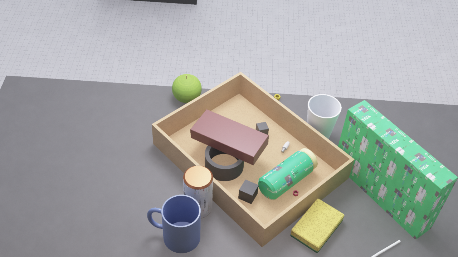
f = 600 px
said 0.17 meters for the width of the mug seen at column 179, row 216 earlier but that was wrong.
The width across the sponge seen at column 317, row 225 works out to 0.08 meters.
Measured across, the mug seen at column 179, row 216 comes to 0.09 meters.
